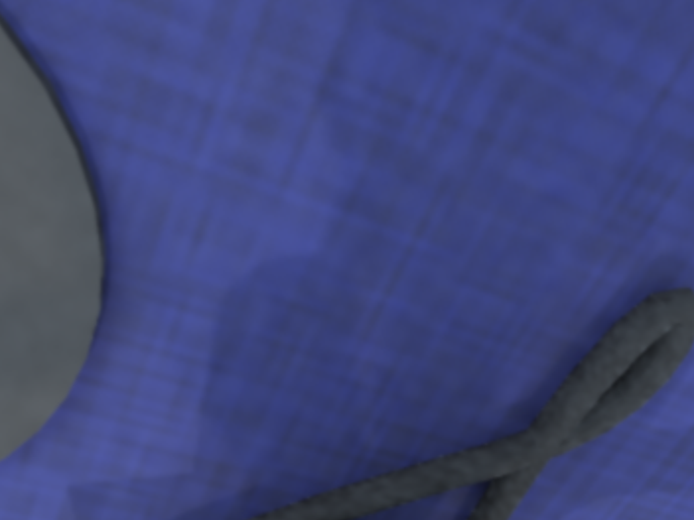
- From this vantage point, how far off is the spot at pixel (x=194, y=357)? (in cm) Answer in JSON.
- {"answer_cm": 10.1}
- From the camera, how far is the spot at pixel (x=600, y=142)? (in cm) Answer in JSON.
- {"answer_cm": 10.1}
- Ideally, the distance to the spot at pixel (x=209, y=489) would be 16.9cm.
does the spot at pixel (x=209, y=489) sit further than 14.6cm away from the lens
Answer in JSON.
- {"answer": false}
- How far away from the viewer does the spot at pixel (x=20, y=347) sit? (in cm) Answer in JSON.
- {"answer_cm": 9.1}
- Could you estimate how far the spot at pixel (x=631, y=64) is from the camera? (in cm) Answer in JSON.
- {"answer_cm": 9.7}
